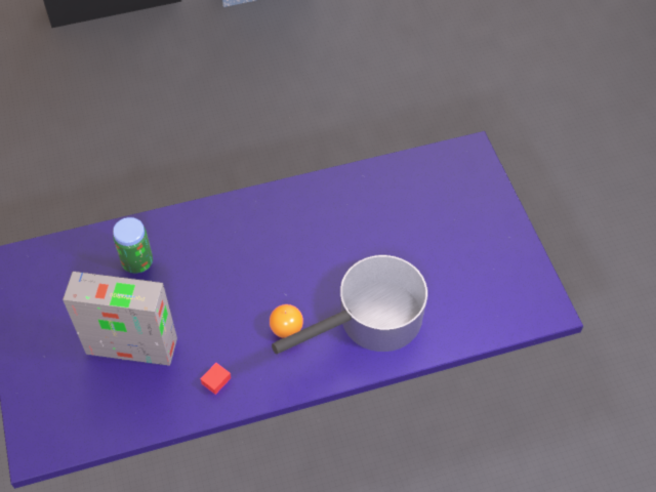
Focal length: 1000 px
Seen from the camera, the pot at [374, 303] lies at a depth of 2.1 meters.
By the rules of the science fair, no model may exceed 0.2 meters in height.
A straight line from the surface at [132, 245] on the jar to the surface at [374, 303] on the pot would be 0.5 meters long.
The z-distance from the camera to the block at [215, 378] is 1.9 meters.
